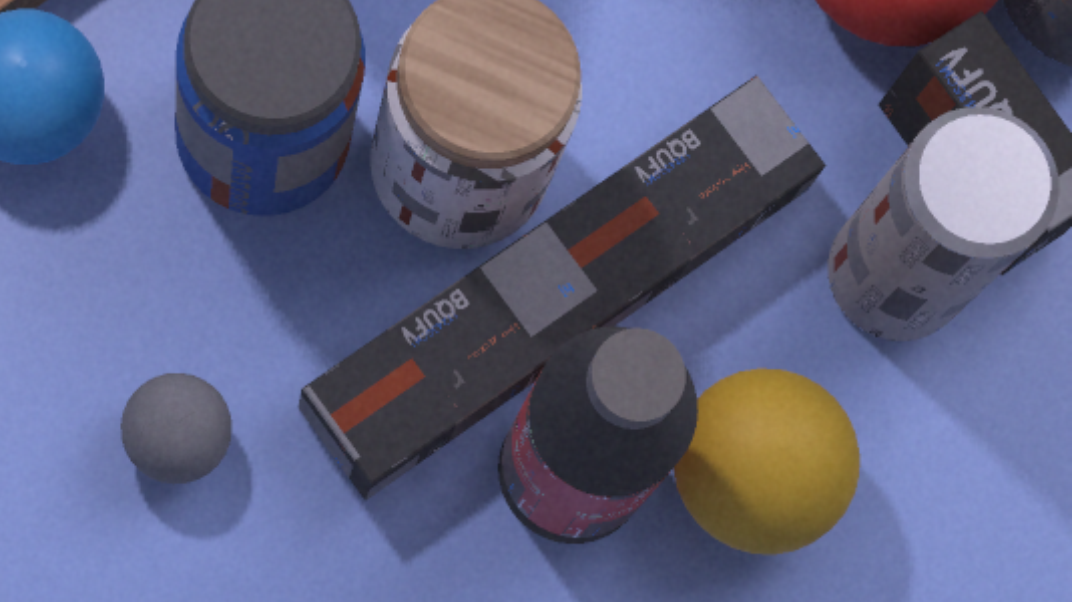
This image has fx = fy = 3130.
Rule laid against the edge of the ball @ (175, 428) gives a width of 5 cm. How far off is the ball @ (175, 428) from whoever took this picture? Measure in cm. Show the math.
True span ≈ 5.0 cm, as given
Endpoints: (121, 428), (231, 428)
Apparent span = 231 − 121 = 110 px
Distance = focal length × true span ÷ apparent span = 3130 × 5.0 ÷ 110 = 142.3 cm
